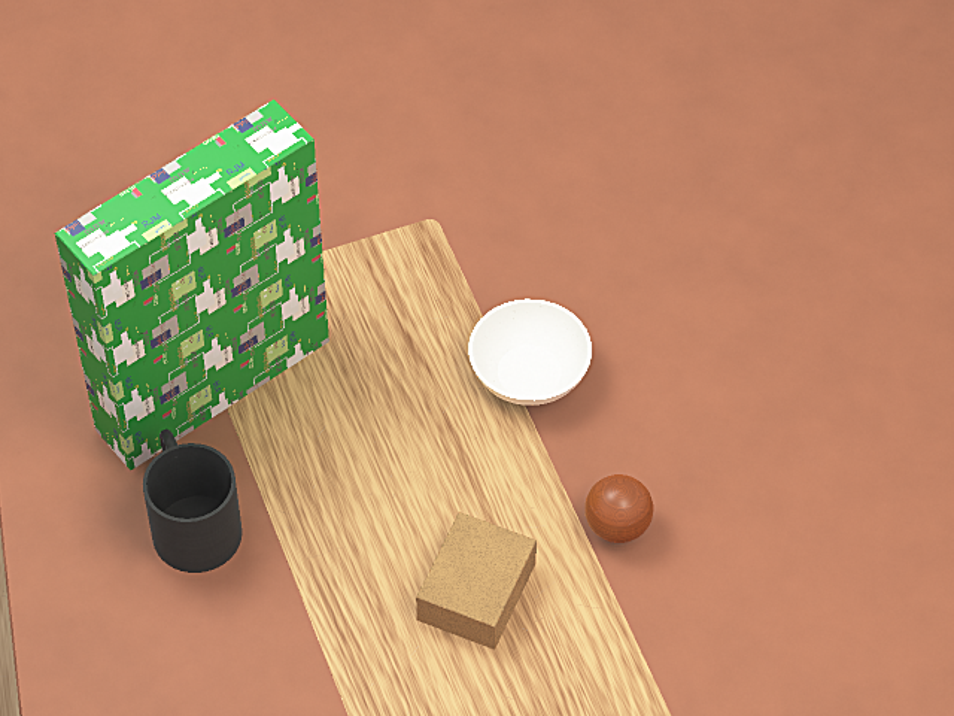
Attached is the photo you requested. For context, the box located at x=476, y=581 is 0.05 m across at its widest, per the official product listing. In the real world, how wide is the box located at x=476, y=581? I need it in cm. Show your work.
Physical span = 5.0 cm (your figure)
So the width is 5.0 cm.
